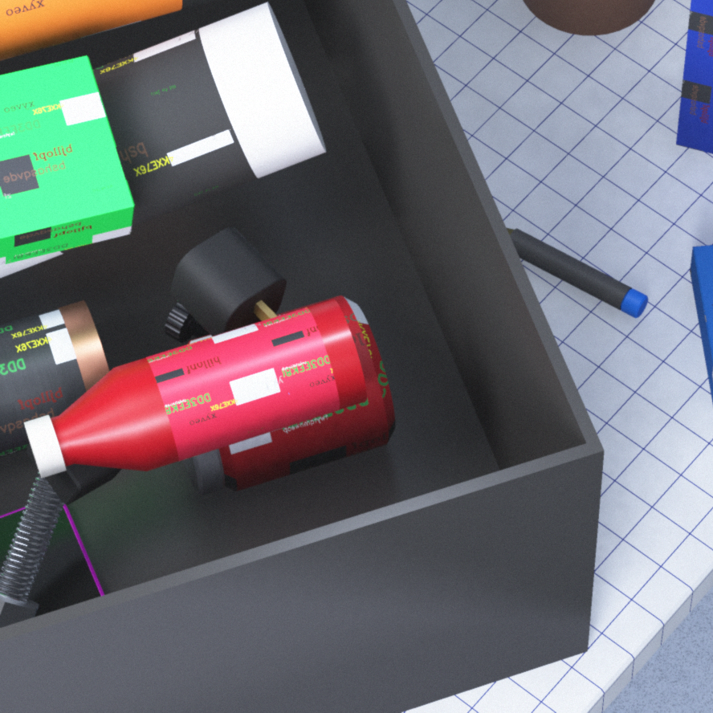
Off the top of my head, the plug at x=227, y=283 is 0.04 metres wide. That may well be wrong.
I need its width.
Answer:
0.05 metres.
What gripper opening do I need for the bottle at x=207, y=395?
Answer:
0.06 metres.
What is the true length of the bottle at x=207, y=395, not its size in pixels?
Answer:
0.17 metres.
